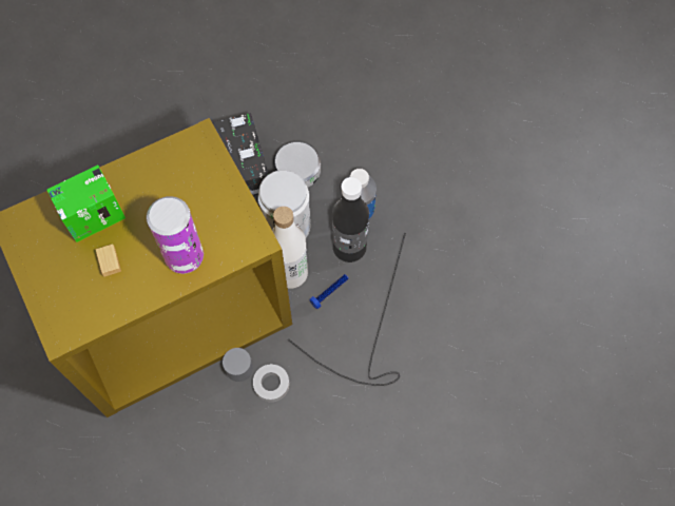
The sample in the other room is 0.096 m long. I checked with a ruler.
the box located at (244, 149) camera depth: 1.6 m.
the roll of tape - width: 0.06 m.
